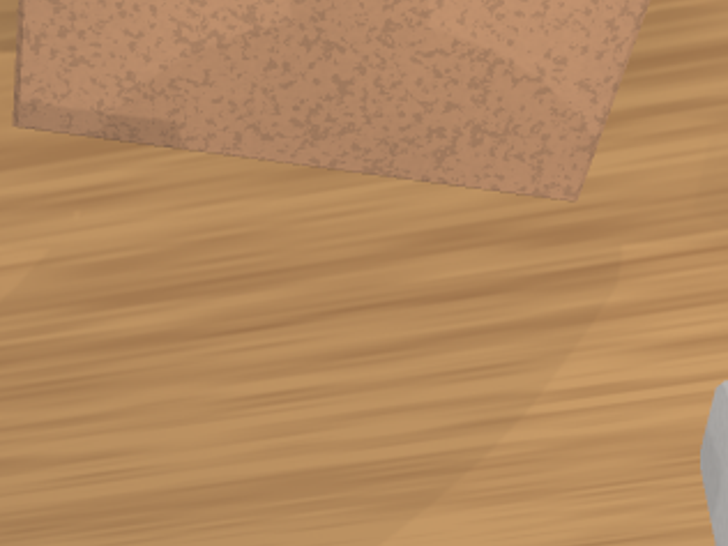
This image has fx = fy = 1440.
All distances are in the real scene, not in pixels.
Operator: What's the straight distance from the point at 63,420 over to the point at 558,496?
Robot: 87 mm
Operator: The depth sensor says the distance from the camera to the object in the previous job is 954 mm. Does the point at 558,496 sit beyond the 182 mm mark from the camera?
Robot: yes
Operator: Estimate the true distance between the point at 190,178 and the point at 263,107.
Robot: 43 mm
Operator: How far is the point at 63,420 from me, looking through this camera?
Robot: 240 mm
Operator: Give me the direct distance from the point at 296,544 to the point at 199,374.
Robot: 47 mm
